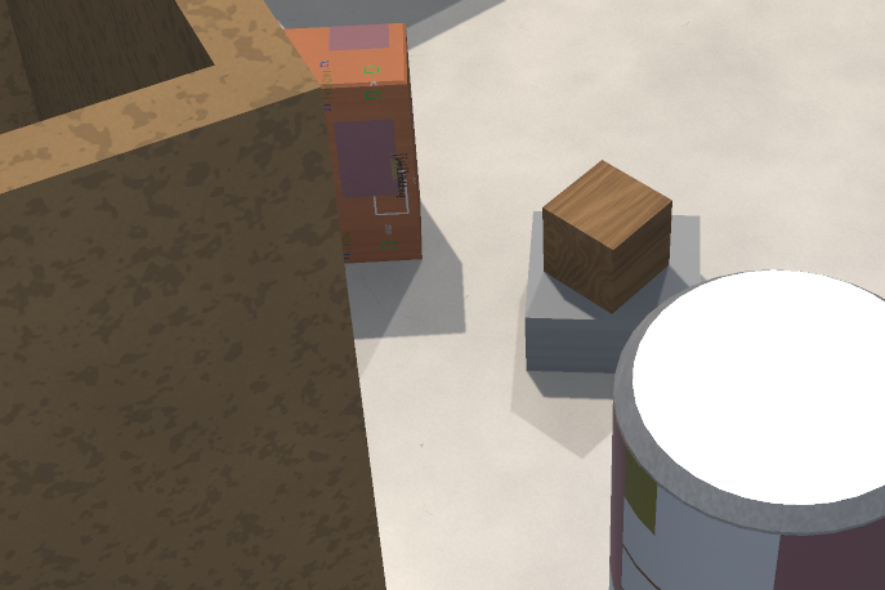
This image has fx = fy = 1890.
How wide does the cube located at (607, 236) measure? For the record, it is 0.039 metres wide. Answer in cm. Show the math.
Physical size ≈ 3.9 cm (given)
There's nothing to calculate: the width is 3.9 cm.
